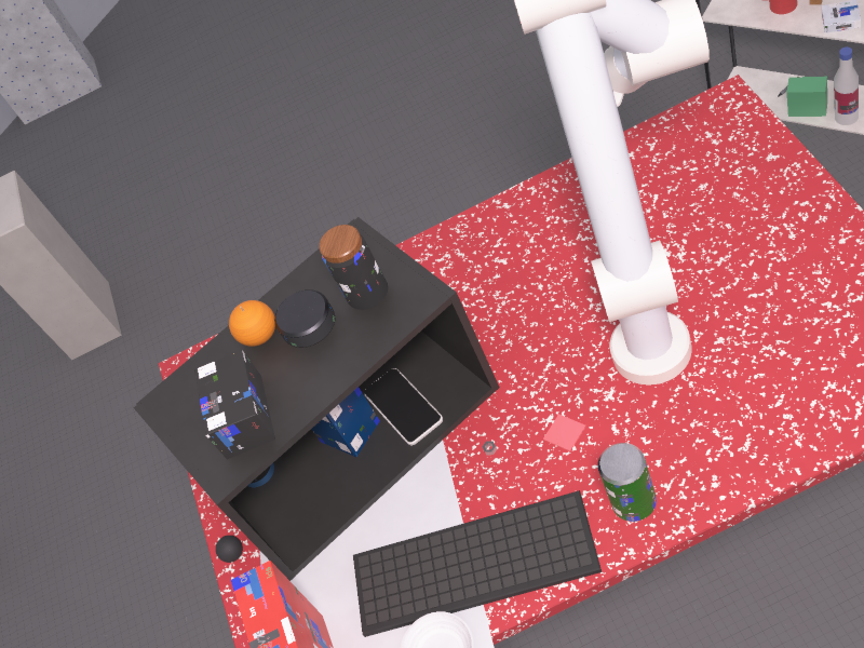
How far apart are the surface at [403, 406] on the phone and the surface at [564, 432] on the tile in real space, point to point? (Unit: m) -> 0.27 metres
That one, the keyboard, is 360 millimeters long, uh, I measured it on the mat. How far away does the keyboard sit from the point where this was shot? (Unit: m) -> 1.7 metres
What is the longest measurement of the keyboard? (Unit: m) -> 0.36 metres
